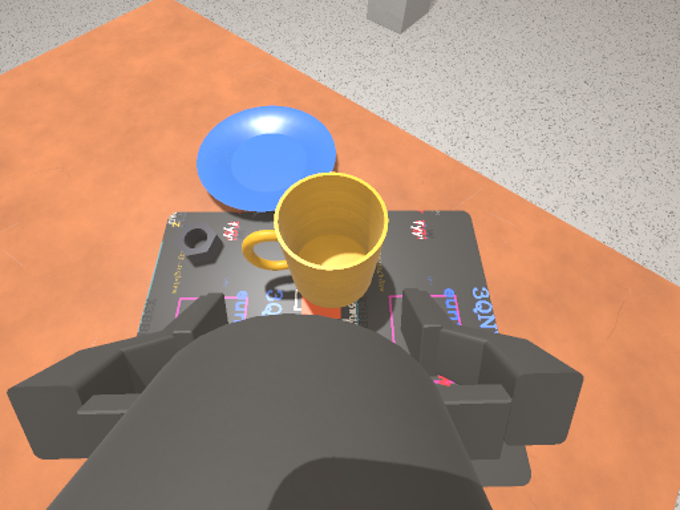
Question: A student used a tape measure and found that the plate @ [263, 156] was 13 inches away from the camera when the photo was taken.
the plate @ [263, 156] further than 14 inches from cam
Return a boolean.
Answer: false

